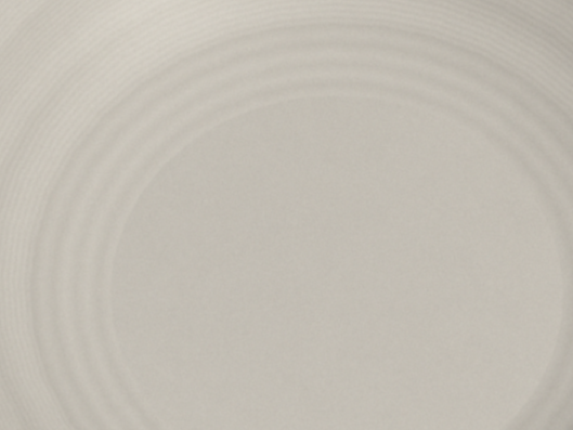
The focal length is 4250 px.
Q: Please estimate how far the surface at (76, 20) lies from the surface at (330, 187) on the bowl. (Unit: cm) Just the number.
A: 5.2
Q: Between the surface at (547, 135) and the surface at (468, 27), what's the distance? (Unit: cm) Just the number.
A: 2.4
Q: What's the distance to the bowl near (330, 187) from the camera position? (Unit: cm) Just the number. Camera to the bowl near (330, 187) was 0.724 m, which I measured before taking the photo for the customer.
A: 72.4
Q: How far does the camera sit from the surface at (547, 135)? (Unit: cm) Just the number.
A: 72.7
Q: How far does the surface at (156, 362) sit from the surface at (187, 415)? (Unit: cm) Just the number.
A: 1.1
